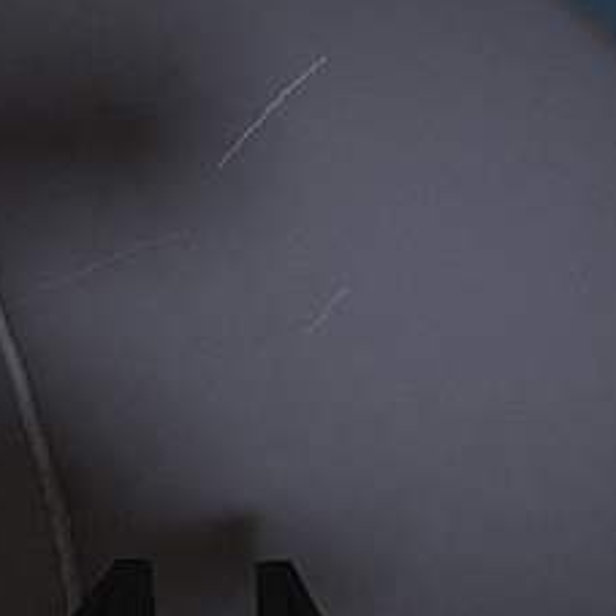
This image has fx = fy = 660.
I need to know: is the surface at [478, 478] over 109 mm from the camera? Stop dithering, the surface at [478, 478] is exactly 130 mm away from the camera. yes
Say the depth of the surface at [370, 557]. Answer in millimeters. 131 mm
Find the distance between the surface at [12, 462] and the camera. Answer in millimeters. 125 mm
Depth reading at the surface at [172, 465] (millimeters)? 126 mm
